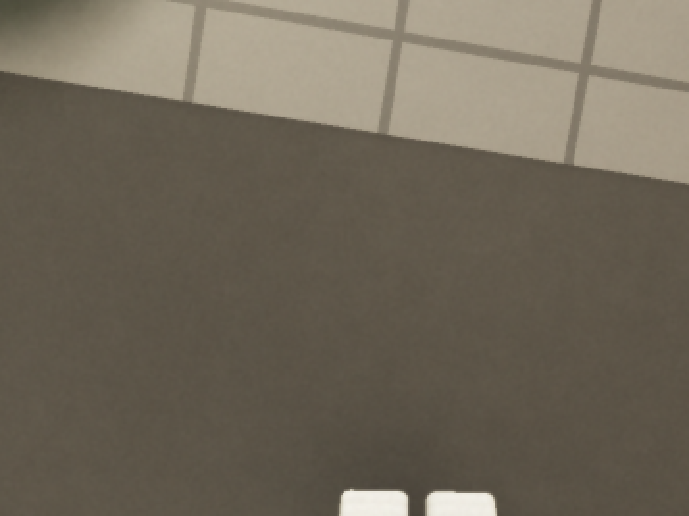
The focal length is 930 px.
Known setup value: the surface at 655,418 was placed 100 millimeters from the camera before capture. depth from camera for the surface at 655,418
The camera is 100 millimeters from the surface at 655,418.
